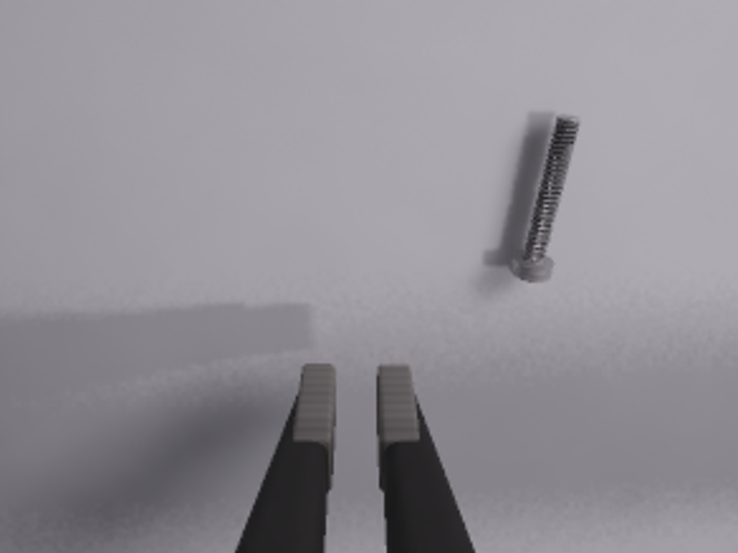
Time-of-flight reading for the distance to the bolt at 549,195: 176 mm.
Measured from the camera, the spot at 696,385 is 236 mm away.
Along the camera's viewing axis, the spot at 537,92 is 168 mm out.
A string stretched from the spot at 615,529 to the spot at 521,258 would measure 187 mm.
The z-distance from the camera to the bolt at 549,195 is 176 mm.
